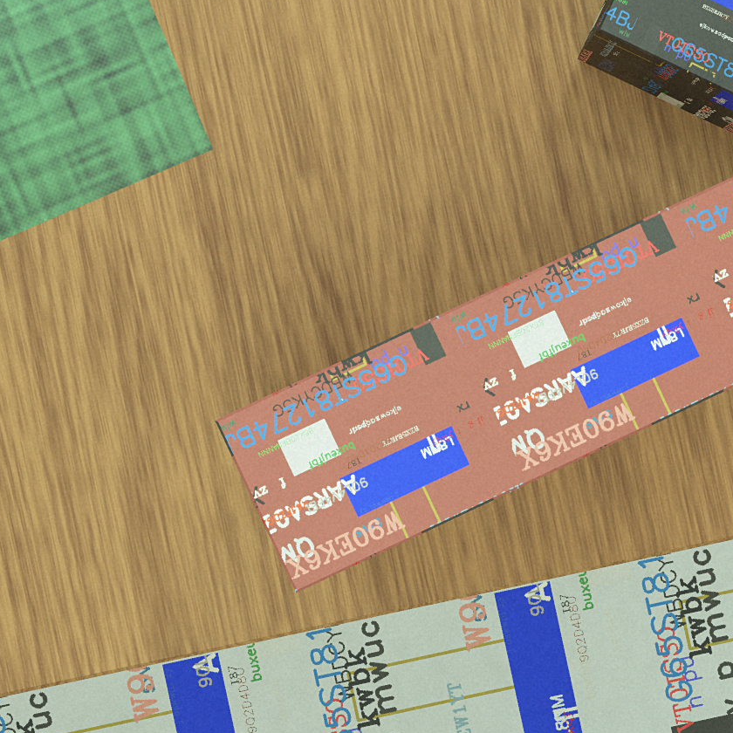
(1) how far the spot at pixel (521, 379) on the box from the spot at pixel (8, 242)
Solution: Roughly 33.9 centimeters in a straight line.
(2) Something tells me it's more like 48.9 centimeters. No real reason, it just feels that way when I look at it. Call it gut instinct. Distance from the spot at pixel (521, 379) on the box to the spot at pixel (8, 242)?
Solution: Somewhere around 33.9 centimeters.
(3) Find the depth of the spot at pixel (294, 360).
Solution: The camera is 76.6 centimeters from the spot at pixel (294, 360).
